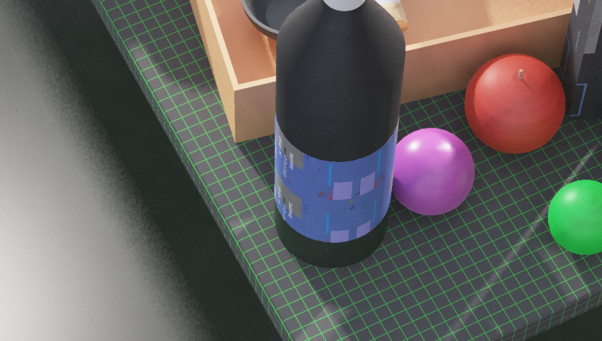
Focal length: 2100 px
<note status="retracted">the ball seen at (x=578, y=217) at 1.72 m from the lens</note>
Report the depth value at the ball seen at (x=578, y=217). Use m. Approx. 1.56 m
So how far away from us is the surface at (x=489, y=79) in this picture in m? Approx. 1.61 m
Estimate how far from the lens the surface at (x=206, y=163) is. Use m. Approx. 1.64 m
